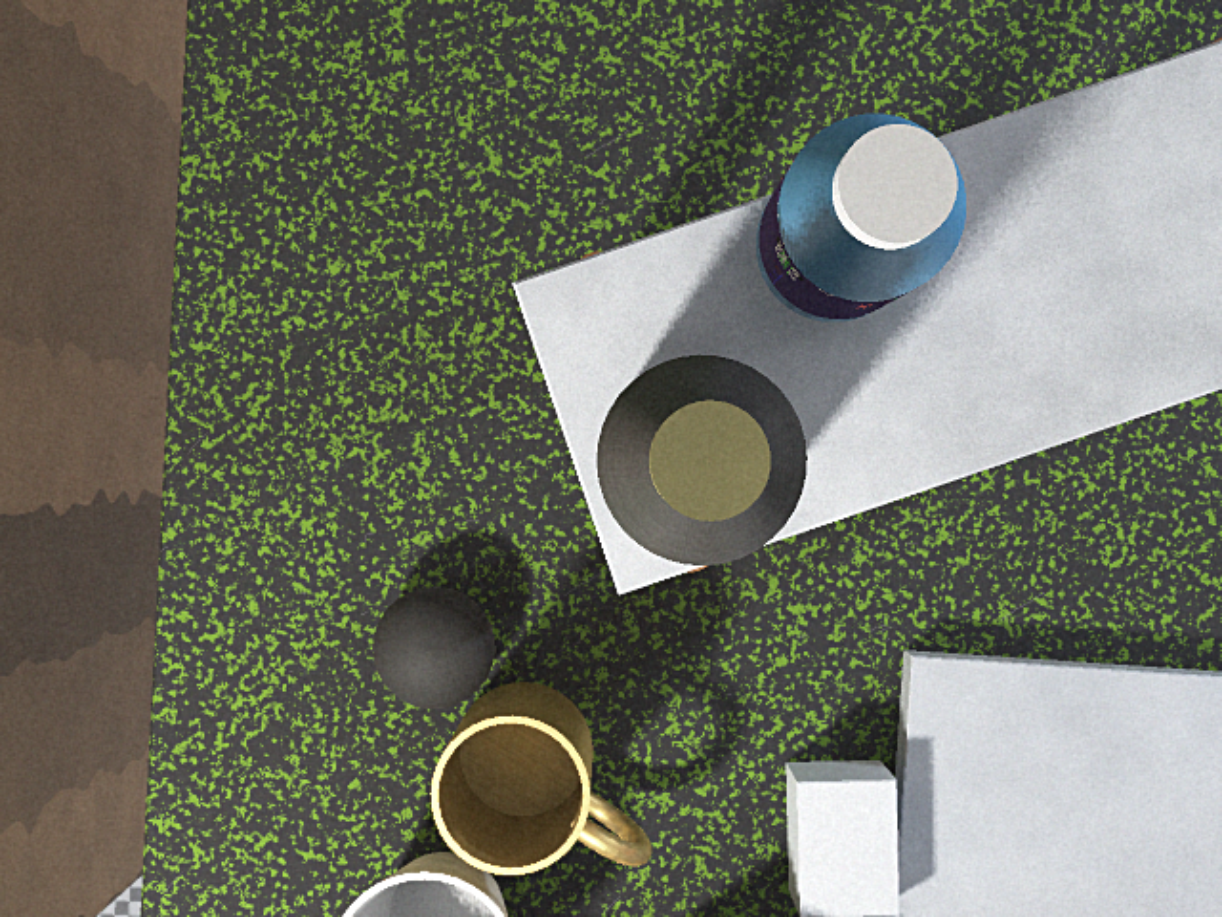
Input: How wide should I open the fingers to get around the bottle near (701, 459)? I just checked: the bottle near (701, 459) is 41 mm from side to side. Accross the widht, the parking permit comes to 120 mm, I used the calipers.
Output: 41 mm
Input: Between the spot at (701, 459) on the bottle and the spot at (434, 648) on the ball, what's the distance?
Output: 286 mm
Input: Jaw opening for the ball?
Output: 40 mm
